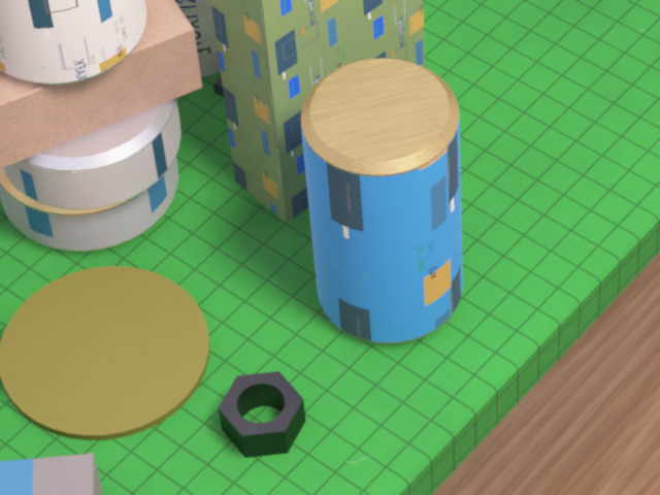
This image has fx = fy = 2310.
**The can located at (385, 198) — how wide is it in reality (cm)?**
6.5 cm or so.

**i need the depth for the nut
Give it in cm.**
The depth is 101 cm.

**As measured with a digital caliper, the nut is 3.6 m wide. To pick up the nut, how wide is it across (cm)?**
About 3.6 cm, going by the photo. Is 3.6 m a typo?

